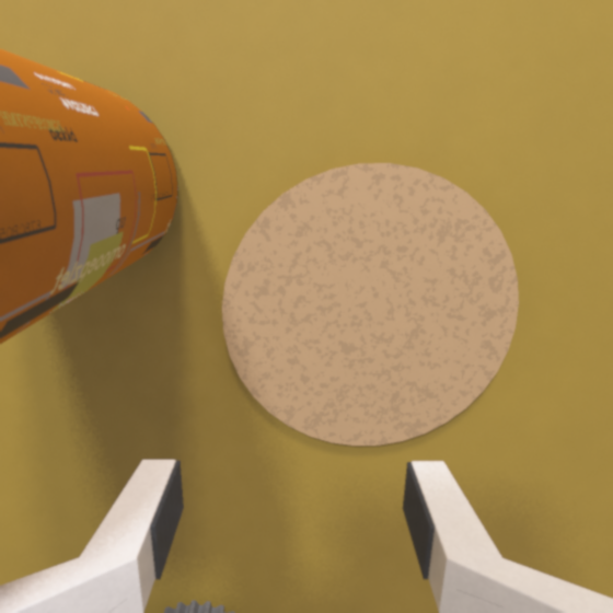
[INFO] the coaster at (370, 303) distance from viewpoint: 15.2 centimeters
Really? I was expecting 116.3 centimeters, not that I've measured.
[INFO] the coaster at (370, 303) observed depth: 15.2 centimeters
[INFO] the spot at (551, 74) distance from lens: 13.6 centimeters
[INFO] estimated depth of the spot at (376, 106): 13.8 centimeters
